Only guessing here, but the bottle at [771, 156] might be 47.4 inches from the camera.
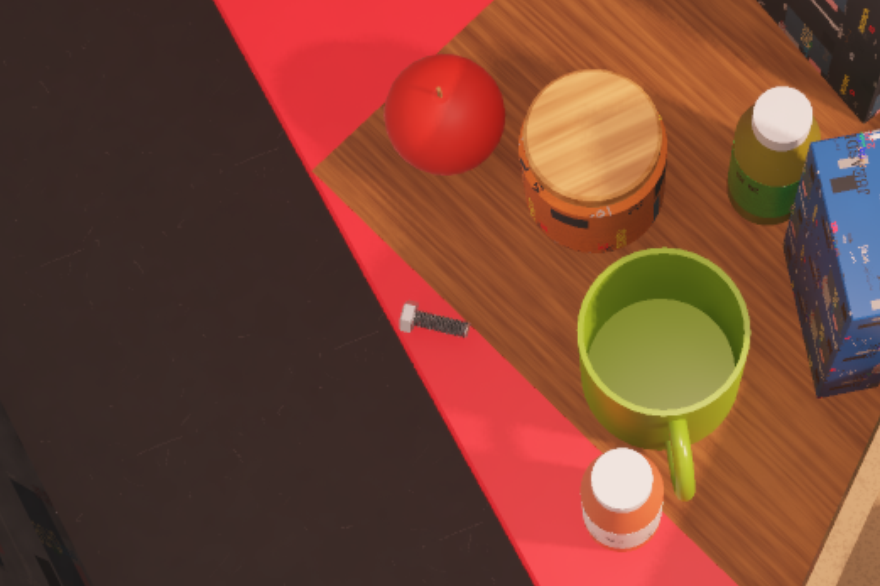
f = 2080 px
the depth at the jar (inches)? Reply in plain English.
The camera is separated from the jar by 42.2 inches.
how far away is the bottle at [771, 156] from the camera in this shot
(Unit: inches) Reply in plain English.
The depth of the bottle at [771, 156] is 42 inches.
